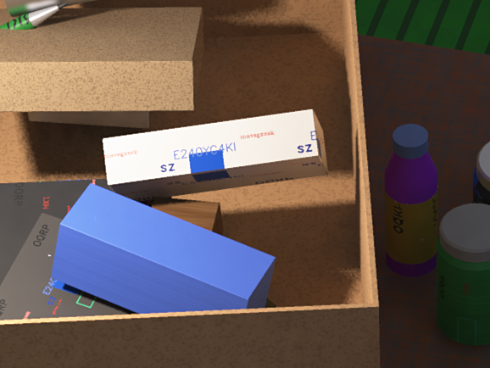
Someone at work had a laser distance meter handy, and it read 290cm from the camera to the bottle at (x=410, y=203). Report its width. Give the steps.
Distance from the camera = 290.0 cm (as stated)
Edge pixels: (385, 200), (437, 200)
Size in pixels = 437 - 385 = 52 px
Focal length ≈ 3370 px
Actual size = distance from the camera * size in pixels / focal length = 290.0 * 52 / 3370 = 4.5 cm
